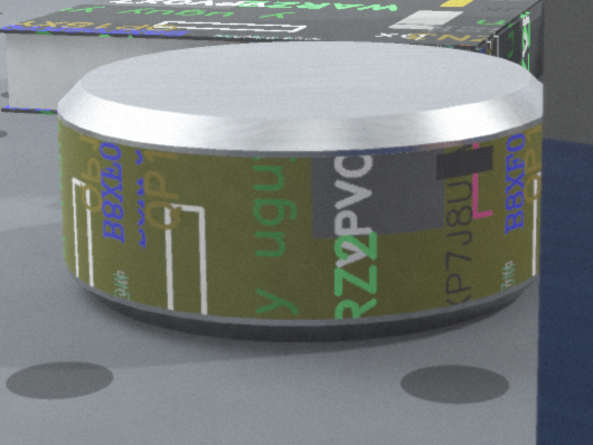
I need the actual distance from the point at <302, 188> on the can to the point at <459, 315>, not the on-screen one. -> The Euclidean distance from the point at <302, 188> on the can to the point at <459, 315> measures 3.5 centimetres.
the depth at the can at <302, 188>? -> The range from the camera to the can at <302, 188> is 23.9 centimetres.
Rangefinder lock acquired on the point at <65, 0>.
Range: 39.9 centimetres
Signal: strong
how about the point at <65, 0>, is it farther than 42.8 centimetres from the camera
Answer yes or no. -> no
